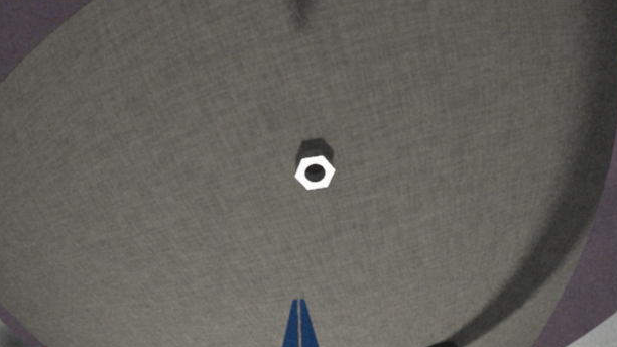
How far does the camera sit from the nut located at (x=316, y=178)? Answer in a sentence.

The distance between the lens and the nut located at (x=316, y=178) is 233mm.

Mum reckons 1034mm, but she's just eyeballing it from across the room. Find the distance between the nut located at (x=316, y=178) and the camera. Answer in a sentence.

The depth of the nut located at (x=316, y=178) is 233mm.

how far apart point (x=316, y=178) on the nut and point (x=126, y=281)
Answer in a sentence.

The Euclidean distance from point (x=316, y=178) on the nut to point (x=126, y=281) measures 273mm.

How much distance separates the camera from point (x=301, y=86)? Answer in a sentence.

The distance between the lens and point (x=301, y=86) is 204mm.

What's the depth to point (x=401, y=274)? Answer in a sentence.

The distance between the lens and point (x=401, y=274) is 304mm.

